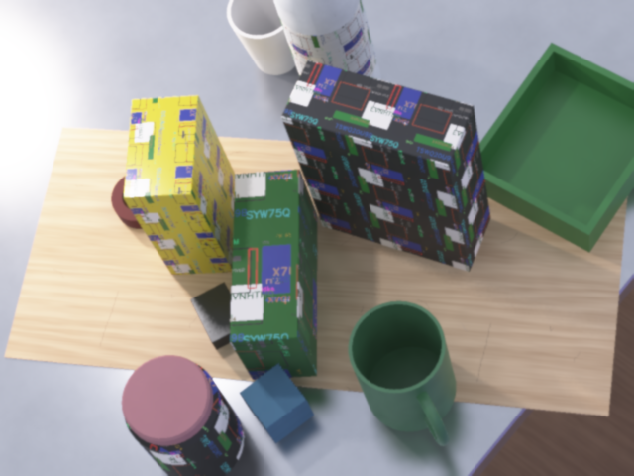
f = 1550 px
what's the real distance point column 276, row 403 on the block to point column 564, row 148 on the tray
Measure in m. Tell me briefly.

~0.37 metres

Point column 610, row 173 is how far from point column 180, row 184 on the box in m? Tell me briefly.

0.41 metres

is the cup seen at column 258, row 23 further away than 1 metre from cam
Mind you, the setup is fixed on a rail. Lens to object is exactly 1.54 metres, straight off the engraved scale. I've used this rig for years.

Yes.

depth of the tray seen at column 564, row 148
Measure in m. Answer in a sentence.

That's 1.46 metres.

